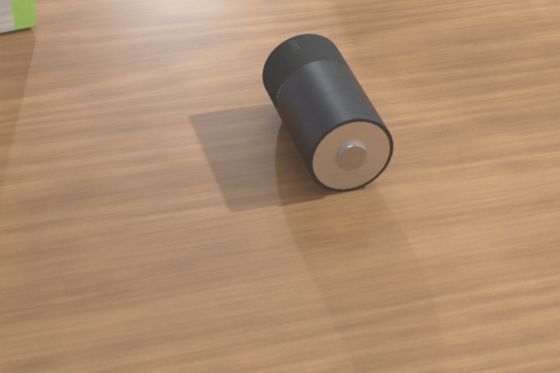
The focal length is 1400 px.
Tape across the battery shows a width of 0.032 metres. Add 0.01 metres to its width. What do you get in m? 0.042 metres.
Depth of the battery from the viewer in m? 0.508 metres.
